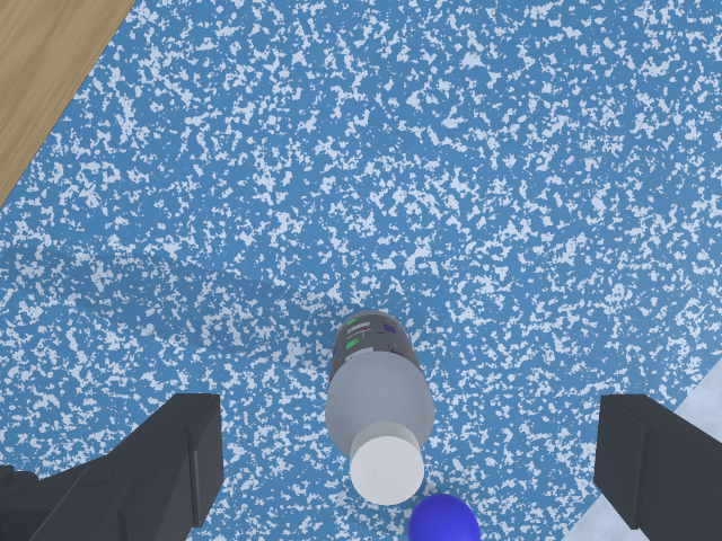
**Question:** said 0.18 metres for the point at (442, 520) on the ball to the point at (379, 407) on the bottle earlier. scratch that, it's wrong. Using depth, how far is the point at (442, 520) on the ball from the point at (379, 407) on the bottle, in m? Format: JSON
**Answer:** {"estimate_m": 0.175}

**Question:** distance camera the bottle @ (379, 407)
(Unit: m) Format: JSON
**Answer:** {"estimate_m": 0.21}

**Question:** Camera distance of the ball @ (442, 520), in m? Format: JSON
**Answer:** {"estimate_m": 0.331}

